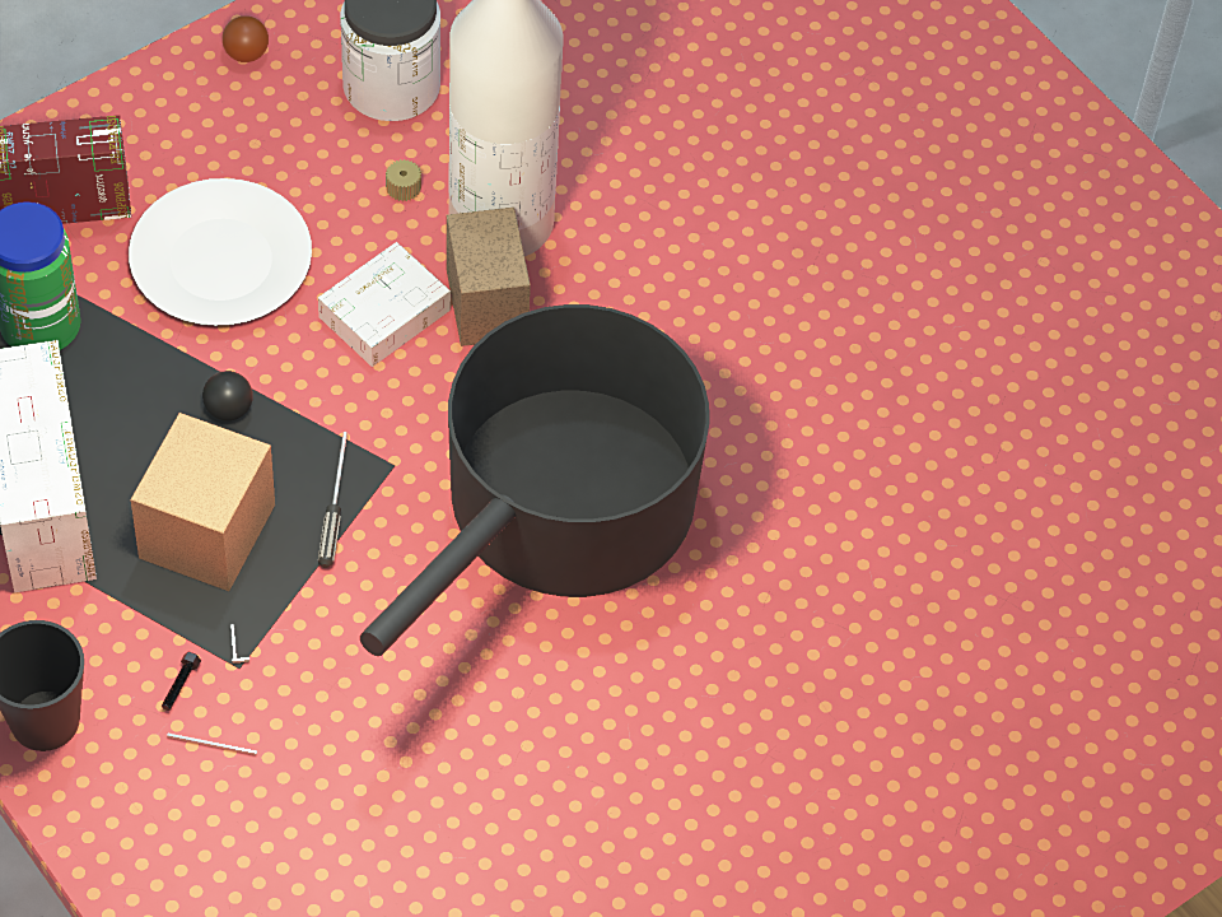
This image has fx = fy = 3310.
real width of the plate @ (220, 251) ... 0.5 feet.
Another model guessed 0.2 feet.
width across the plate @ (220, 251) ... 0.5 feet.
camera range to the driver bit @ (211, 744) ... 8.1 feet.
